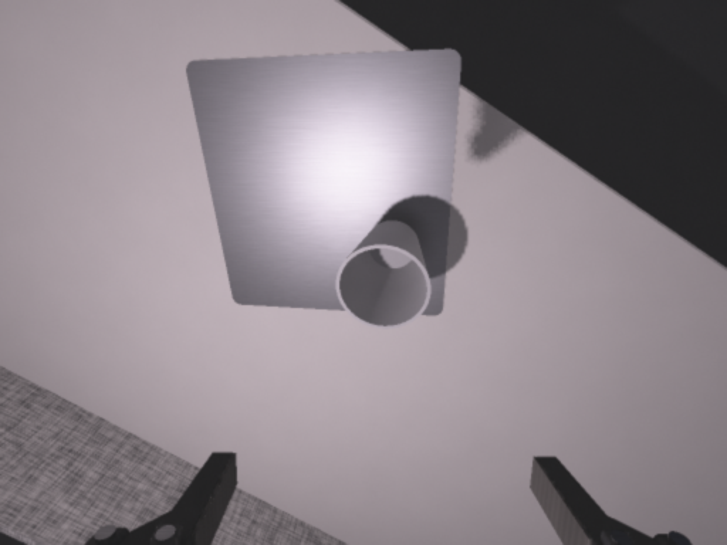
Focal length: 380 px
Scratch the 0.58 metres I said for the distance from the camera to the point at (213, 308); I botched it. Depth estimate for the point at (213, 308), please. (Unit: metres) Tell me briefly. Maybe 0.478 metres.
